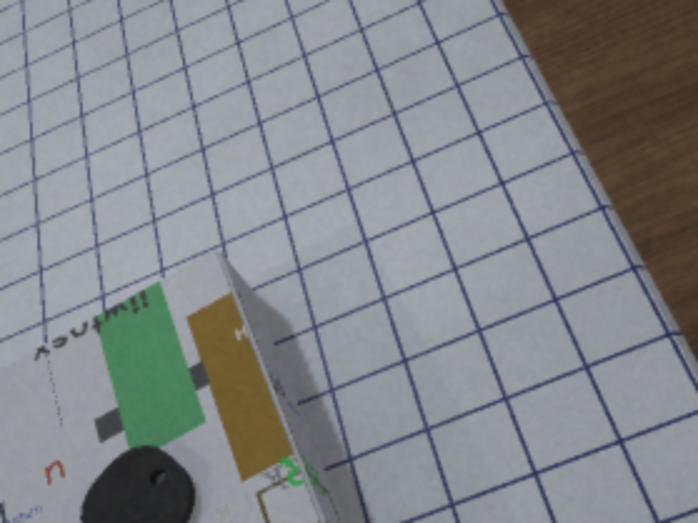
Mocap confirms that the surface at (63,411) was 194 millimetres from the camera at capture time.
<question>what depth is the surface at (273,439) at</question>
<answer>Depth: 174 millimetres.</answer>
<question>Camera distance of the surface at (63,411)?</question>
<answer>No need to estimate: it's 194 millimetres.</answer>
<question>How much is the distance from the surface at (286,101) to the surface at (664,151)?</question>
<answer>I get 656 millimetres.</answer>
